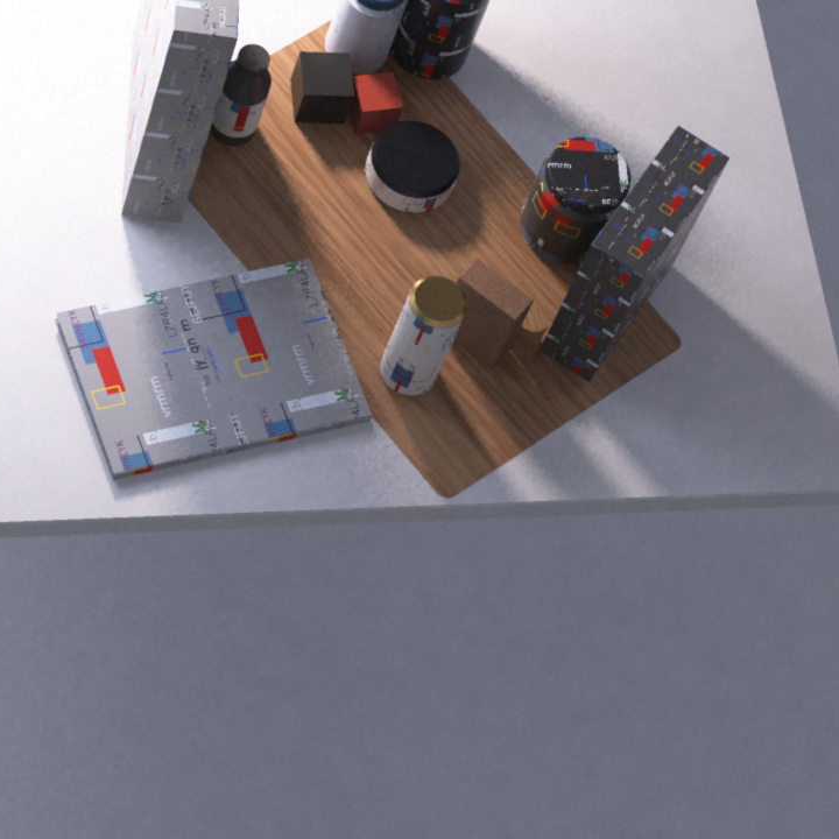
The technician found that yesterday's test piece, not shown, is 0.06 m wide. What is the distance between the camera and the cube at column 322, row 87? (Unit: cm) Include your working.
Actual span ≈ 5.7 cm
Opposite edges: (291, 87), (352, 87)
Span in the image = 352 − 291 = 61 px
Focal length ≈ 3870 px
Depth = focal length × actual span / span in the image = 3870 × 5.7 / 61 = 361.6 cm
